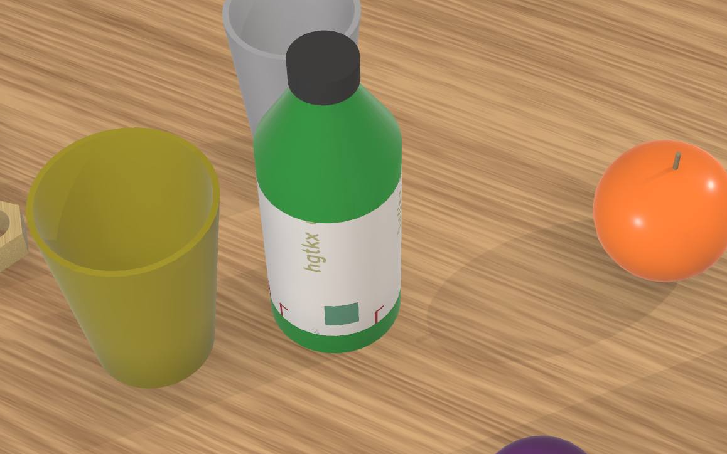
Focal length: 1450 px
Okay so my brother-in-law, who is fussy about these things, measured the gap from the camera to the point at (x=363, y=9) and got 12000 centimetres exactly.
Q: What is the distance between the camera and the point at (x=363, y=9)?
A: 12000 centimetres can't be right. It looks like about 84.7 centimetres.
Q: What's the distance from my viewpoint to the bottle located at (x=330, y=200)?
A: ~60.7 centimetres.
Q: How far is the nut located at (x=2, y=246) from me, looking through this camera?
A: ~72.1 centimetres.
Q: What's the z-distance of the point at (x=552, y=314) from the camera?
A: ~71 centimetres.
